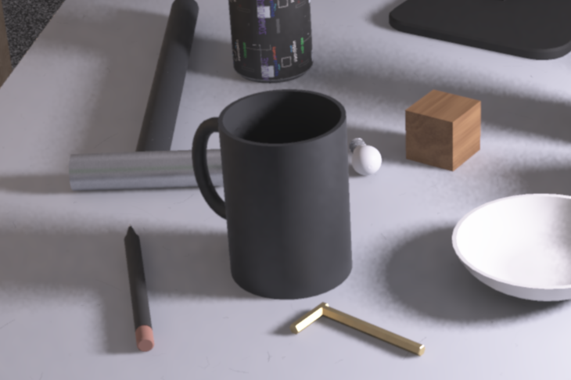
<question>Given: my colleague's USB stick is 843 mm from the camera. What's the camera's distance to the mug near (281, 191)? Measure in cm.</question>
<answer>93 cm.</answer>
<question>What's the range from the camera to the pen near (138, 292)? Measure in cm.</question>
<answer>96.5 cm.</answer>
